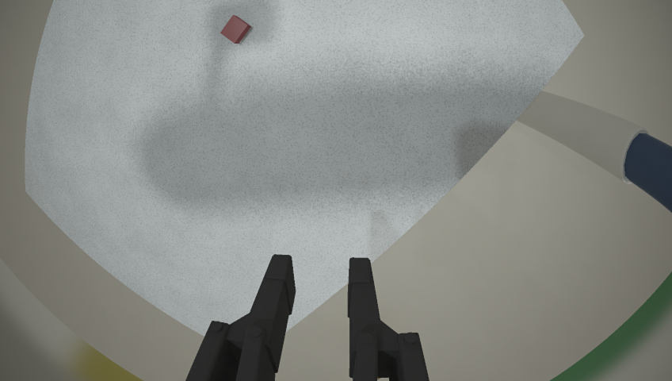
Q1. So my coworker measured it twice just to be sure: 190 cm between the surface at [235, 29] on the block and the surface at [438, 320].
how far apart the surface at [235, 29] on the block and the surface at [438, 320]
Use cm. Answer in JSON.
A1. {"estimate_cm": 190}

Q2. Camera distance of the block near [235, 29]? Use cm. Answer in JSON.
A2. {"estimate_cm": 21.5}

